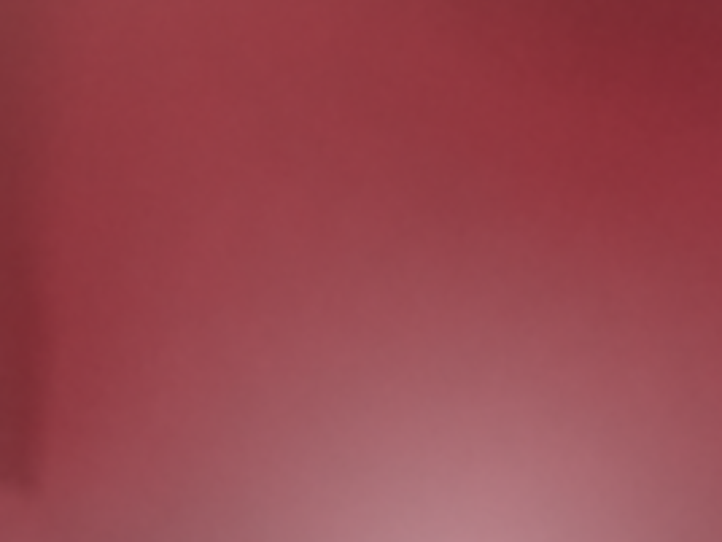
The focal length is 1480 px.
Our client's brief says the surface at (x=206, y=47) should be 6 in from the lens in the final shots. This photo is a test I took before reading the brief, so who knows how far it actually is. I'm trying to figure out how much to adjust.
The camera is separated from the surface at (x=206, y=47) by 4 in.
